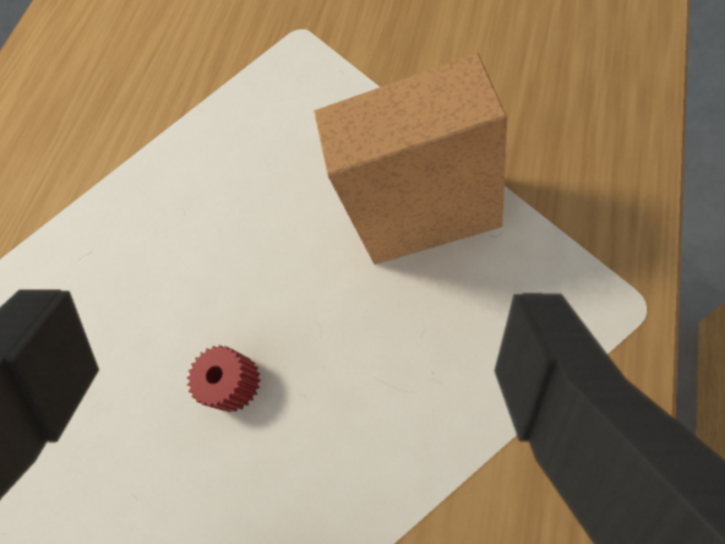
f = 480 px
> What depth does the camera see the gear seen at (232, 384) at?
Its depth is about 24 centimeters.
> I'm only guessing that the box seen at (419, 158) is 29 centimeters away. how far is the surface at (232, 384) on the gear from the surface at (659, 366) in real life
Roughly 20 centimeters.
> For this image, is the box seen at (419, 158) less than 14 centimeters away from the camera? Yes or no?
no
